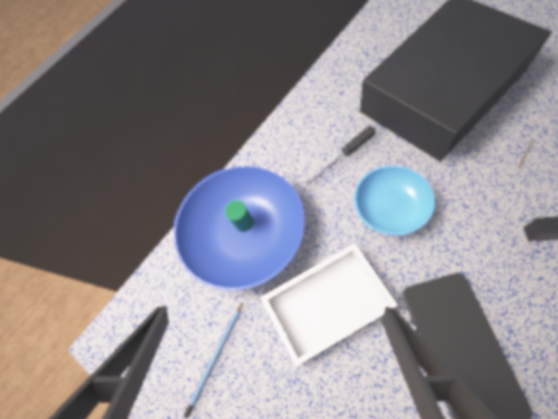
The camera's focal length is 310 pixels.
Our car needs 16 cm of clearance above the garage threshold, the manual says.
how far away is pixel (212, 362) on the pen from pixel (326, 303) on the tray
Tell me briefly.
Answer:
That's roughly 15 cm.
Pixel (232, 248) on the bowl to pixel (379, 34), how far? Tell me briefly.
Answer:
Estimated: 44 cm.
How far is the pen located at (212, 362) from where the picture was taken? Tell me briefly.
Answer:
The depth is 36 cm.
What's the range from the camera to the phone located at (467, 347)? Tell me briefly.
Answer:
It's 32 cm away.
